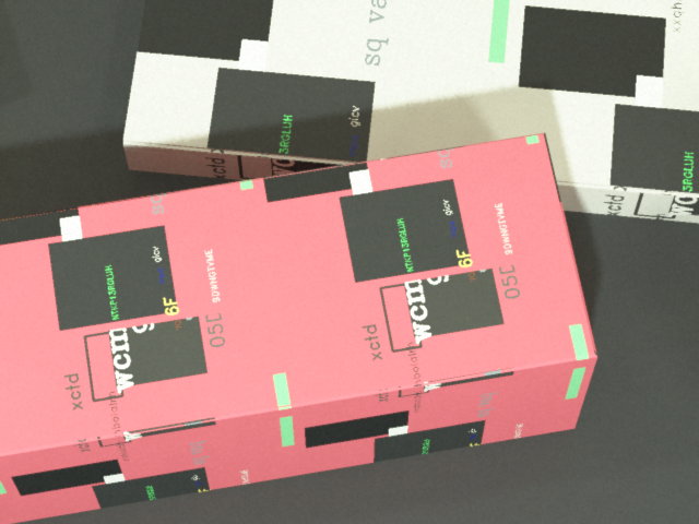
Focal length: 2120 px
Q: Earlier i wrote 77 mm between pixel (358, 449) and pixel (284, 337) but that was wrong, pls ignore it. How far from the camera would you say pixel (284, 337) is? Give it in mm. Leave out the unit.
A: 618
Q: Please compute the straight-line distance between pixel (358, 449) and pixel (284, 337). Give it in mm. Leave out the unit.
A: 59
